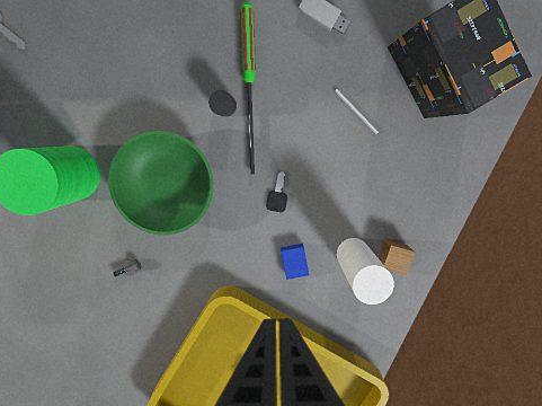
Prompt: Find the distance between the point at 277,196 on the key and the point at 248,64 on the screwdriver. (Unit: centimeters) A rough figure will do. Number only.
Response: 12

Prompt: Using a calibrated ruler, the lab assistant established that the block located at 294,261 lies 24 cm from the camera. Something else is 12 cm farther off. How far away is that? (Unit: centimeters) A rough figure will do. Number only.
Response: 36

